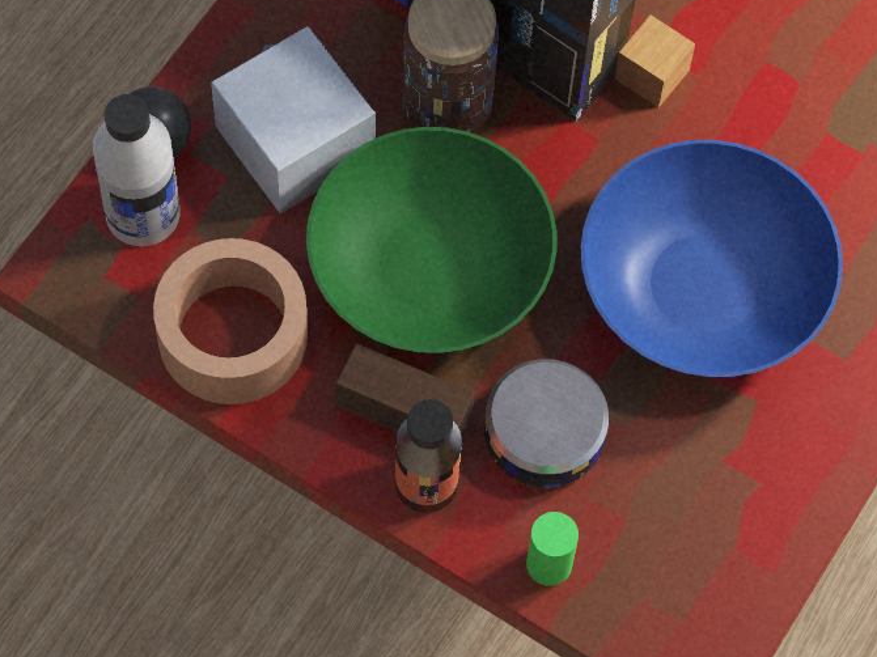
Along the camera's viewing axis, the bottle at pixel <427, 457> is 1.77 meters out.
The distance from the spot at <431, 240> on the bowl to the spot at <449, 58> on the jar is 0.14 meters.
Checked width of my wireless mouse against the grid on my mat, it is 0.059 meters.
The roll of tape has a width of 0.1 meters.
